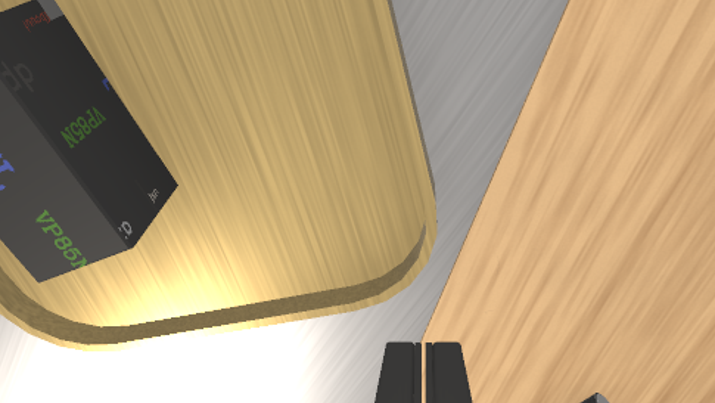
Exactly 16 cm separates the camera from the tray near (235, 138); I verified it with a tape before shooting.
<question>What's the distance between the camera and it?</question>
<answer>Seen from the camera, the tray near (235, 138) lies at a depth of 16 cm.</answer>
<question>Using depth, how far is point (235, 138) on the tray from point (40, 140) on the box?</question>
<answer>Between point (235, 138) on the tray and point (40, 140) on the box, the distance is 4.5 cm.</answer>
